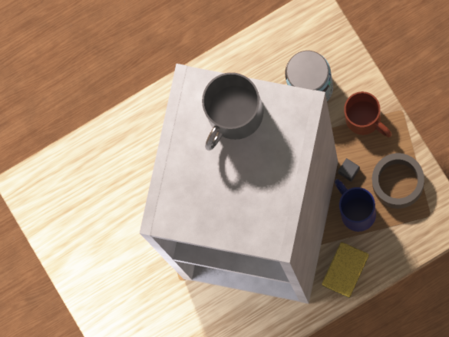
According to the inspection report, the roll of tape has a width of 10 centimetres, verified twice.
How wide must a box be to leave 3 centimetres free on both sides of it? 16 centimetres
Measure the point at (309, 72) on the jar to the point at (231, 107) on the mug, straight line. 52 centimetres
